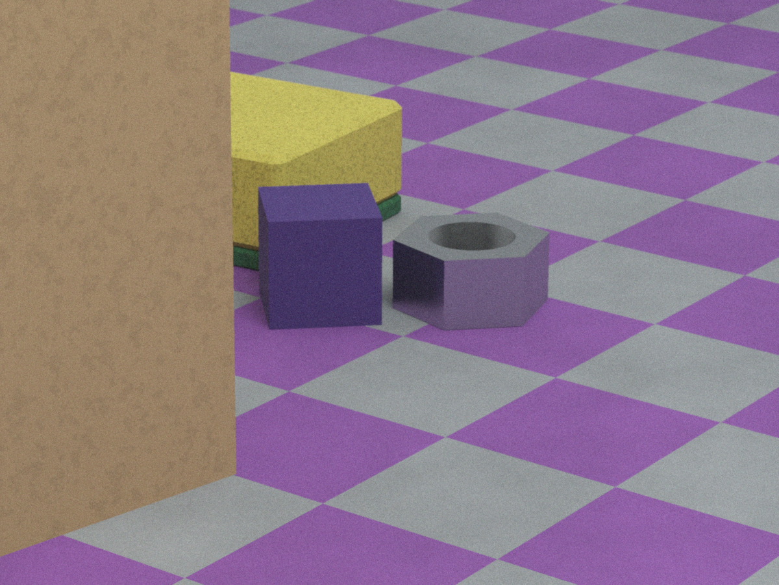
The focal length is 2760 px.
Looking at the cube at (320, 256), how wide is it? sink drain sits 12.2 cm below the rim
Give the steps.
Depth ≈ 75.8 cm
Opposite edges: (259, 258), (382, 254)
Size in pixels = √((382 - 259)² + (258 - 254)²) = 123 px
Physical size = depth × size in pixels / focal length = 75.8 × 123 / 2760 = 3.4 cm
